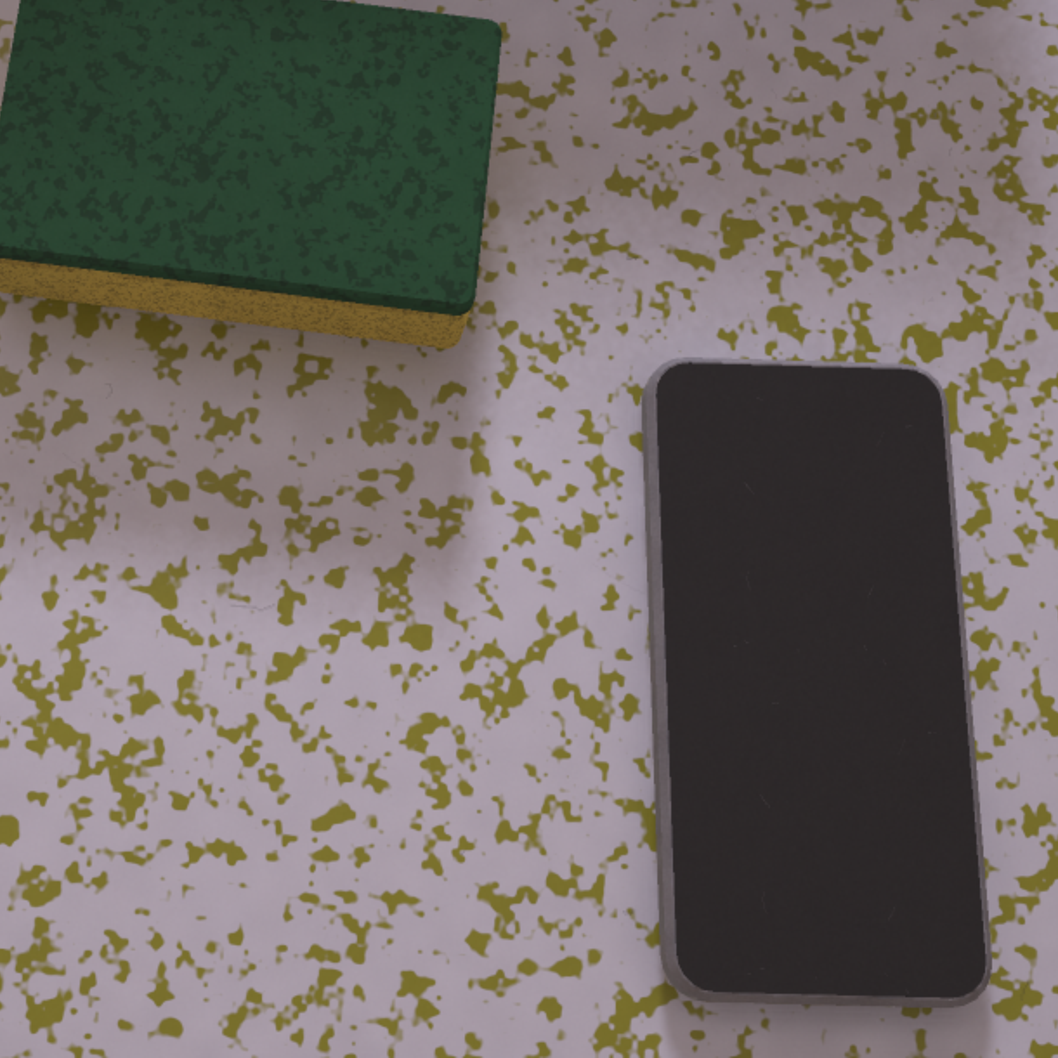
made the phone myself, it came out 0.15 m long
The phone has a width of 0.07 m.
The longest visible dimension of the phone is 0.15 m.
